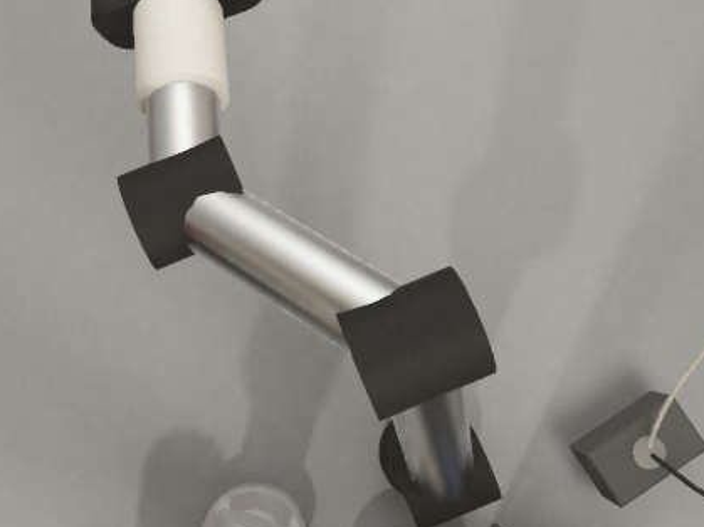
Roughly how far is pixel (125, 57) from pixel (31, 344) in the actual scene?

273 mm

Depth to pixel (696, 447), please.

1016 mm

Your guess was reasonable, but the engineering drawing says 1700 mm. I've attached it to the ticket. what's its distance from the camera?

1700 mm

